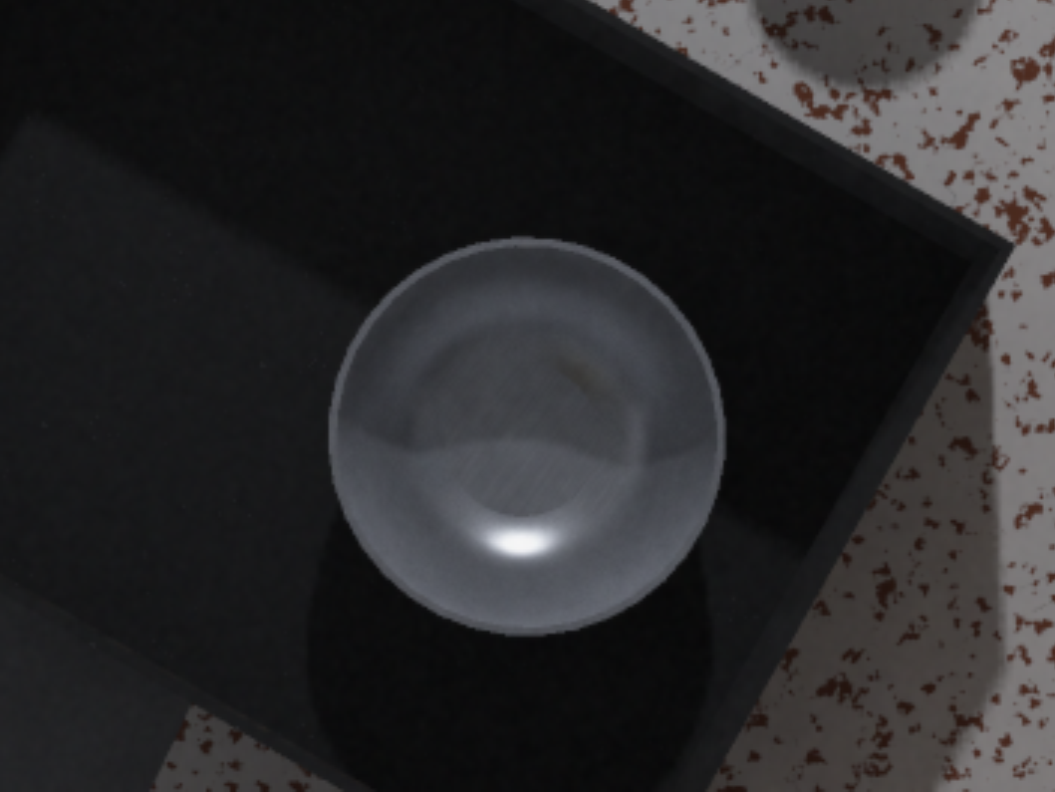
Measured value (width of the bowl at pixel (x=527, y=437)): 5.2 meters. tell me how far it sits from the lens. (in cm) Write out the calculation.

5.2 meters can't be right, so I'll go by the picture.
True span ≈ 14.9 cm
Edge pixels: (330, 437), (721, 437)
Apparent span = 721 − 330 = 391 px
Focal length ≈ 7640 px
Depth = focal length × true span / apparent span = 7640 × 14.9 / 391 = 291.1 cm
